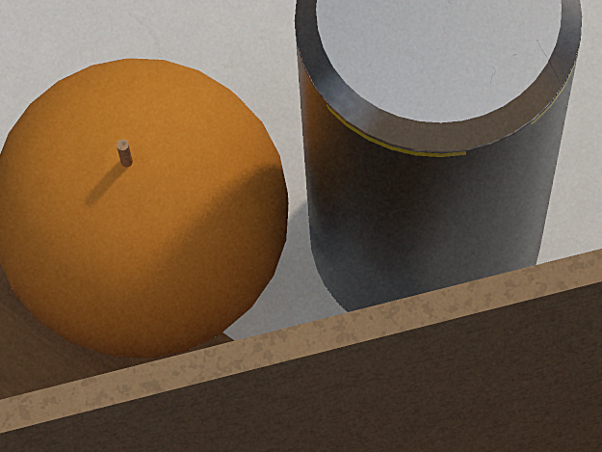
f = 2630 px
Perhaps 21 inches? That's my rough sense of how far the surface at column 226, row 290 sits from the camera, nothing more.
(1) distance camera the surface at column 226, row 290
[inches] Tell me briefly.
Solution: The depth is 22.1 inches.
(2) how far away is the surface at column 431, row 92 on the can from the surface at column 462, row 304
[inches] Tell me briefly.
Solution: Straight line: 4.3 inches.
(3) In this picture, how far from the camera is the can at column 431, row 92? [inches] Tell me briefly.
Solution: It's 18.8 inches away.
